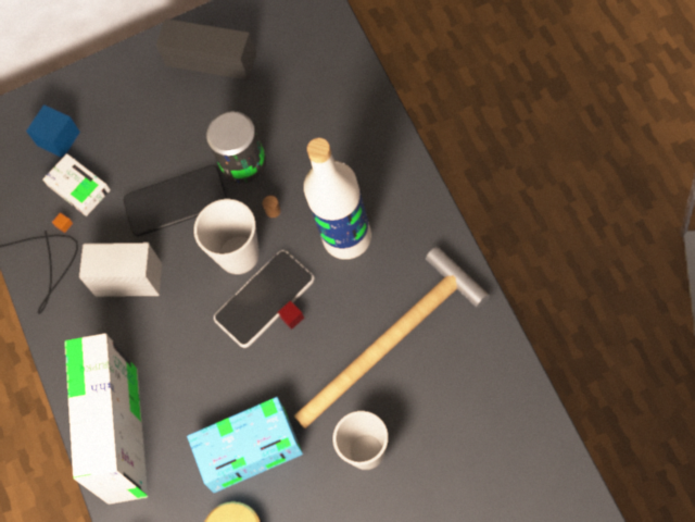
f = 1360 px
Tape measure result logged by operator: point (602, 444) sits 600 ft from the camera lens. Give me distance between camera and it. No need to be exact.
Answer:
600 ft can't be right. It looks like about 9 ft.
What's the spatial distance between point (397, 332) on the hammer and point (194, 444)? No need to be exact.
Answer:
1 ft
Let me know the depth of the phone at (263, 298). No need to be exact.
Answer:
7 ft
